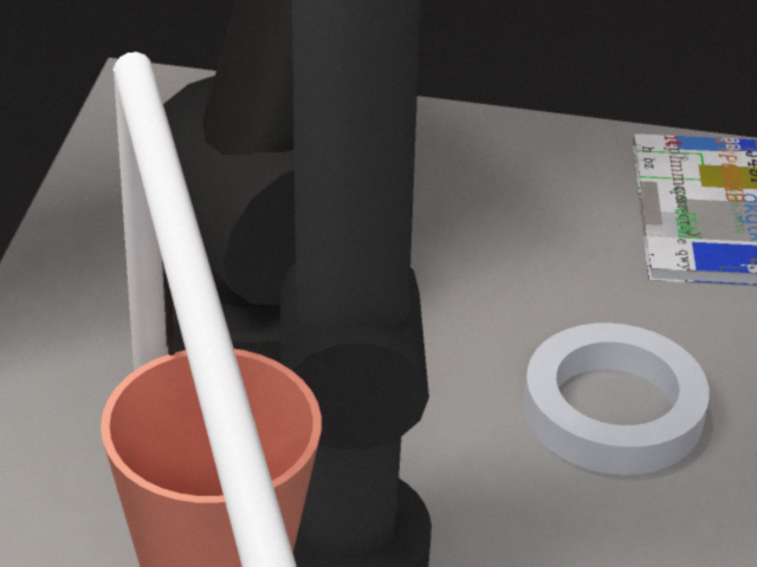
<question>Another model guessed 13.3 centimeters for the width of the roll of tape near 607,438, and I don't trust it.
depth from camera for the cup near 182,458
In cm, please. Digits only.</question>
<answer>70.5</answer>
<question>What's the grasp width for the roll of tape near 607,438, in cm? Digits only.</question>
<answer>11</answer>
